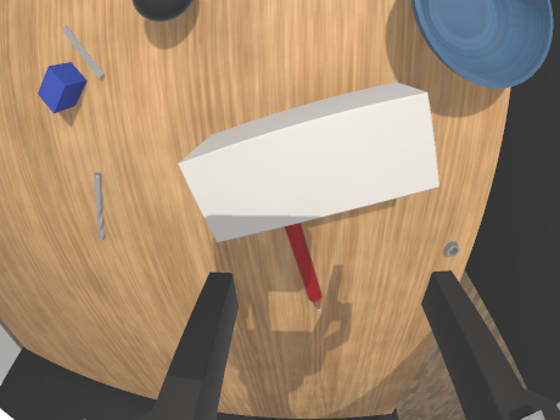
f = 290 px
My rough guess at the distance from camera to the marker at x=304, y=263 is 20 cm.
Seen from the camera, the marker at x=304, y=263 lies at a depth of 24 cm.
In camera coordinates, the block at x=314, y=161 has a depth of 14 cm.
